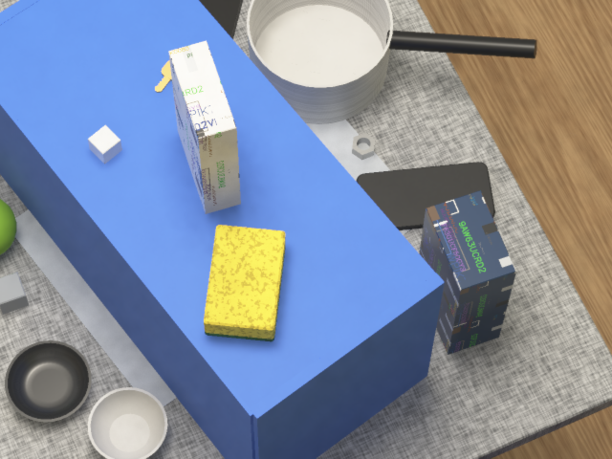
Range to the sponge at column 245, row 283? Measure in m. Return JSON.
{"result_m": 1.92}
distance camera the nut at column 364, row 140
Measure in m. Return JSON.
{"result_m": 2.31}
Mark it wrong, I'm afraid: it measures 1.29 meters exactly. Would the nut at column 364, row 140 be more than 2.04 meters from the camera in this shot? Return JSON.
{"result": false}
